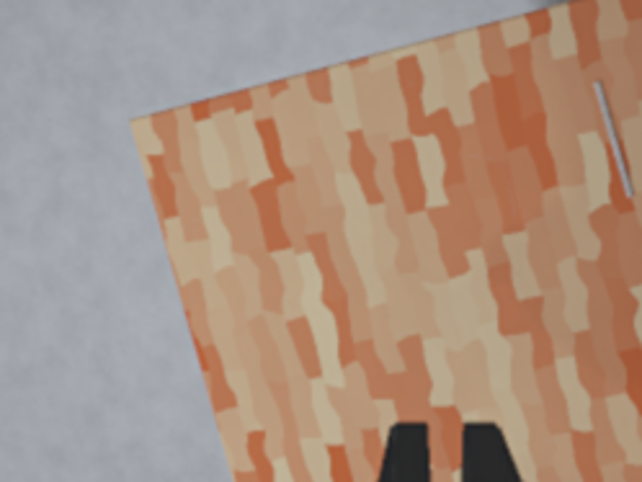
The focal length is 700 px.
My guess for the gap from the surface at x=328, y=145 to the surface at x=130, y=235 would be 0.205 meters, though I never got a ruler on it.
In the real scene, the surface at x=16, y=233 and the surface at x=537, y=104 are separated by 1.143 meters, point to point.
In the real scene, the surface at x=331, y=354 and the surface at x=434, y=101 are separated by 0.169 meters, point to point.
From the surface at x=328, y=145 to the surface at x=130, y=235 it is 0.9 meters.
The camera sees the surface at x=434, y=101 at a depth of 0.392 meters.
